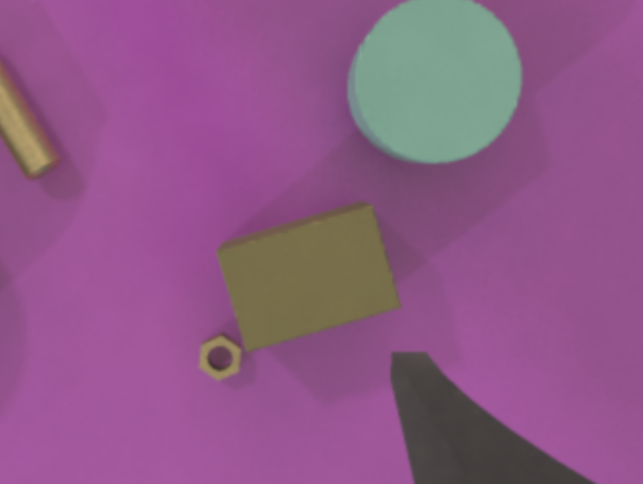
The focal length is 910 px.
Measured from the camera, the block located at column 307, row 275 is 26.4 cm away.
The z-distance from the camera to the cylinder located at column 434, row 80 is 26.6 cm.
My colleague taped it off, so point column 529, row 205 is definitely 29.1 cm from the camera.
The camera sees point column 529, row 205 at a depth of 29.1 cm.
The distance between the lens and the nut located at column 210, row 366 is 28.4 cm.
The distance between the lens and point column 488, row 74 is 25.9 cm.
